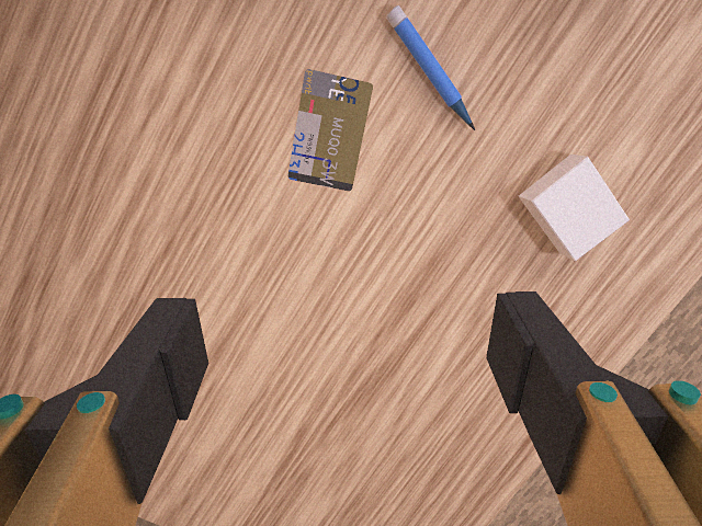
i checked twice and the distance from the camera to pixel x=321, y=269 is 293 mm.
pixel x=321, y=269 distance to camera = 293 mm
